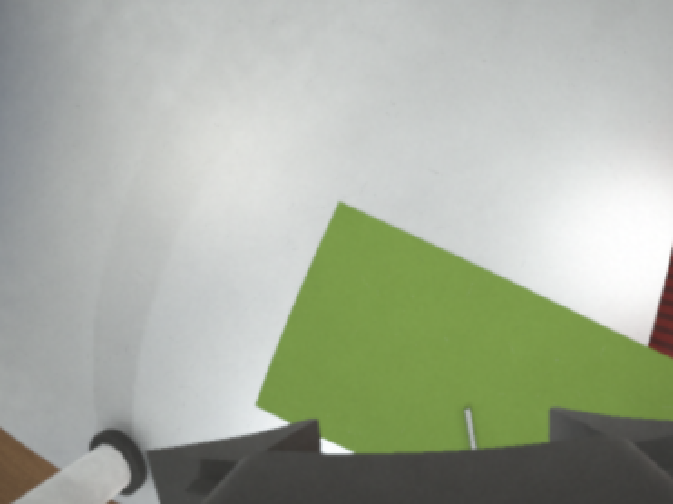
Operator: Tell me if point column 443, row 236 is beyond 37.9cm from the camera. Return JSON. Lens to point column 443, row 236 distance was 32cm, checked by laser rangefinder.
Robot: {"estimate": false}
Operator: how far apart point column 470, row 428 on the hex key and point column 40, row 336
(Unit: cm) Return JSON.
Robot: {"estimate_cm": 45.1}
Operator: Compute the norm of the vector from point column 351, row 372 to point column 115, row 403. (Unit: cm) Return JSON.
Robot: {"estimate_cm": 24.9}
